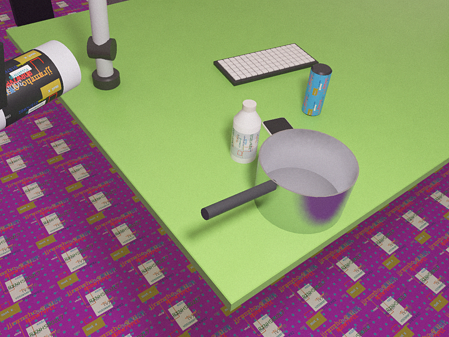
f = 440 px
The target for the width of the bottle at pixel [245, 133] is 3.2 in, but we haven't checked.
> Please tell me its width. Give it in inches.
That'd be about 2.4 in.
